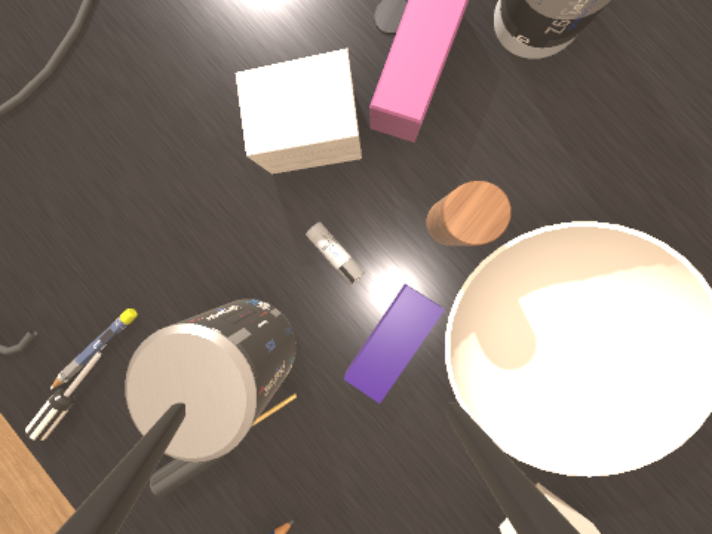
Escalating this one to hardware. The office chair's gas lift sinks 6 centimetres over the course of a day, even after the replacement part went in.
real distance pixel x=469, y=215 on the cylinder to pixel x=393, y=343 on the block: 10.7 centimetres.
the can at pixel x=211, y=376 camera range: 19.4 centimetres.
